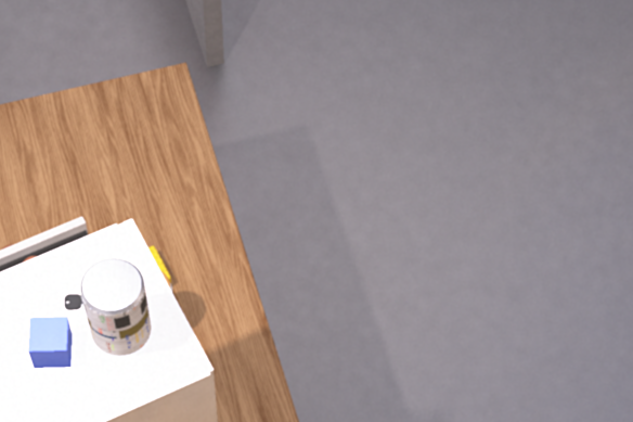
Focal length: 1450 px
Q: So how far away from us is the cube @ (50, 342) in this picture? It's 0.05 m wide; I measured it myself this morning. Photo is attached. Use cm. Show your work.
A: Physical size ≈ 5.0 cm (given)
Opposite edges: (28, 342), (72, 342)
Apparent size = 72 - 28 = 44 px
Distance from the camera = focal length × physical size / apparent size = 1450 × 5.0 / 44 = 164.8 cm
